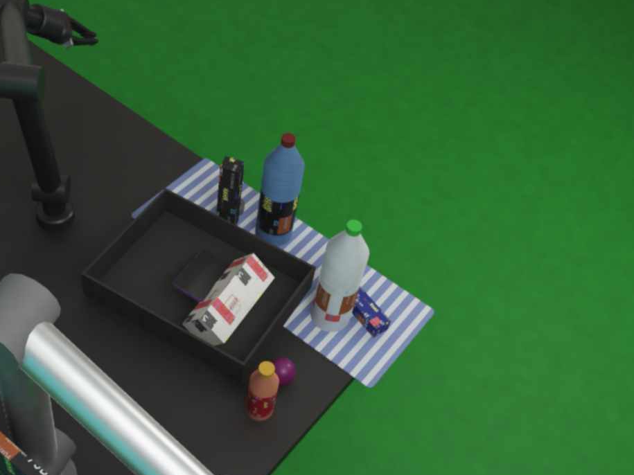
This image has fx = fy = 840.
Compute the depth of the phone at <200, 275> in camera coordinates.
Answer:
About 1822 millimeters
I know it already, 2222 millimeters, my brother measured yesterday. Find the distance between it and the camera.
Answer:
2222 millimeters
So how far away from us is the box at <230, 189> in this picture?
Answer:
About 2290 millimeters
